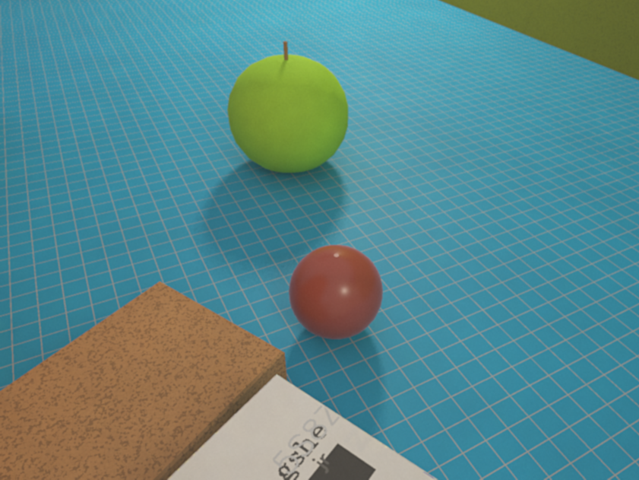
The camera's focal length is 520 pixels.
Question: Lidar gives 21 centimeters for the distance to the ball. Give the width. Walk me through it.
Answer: Depth = 21.0 cm (given)
Edges: (289, 292), (382, 292)
Apparent size = 382 − 289 = 93 px
Physical size = depth × apparent size ÷ focal length = 21.0 × 93 ÷ 520 = 3.8 cm
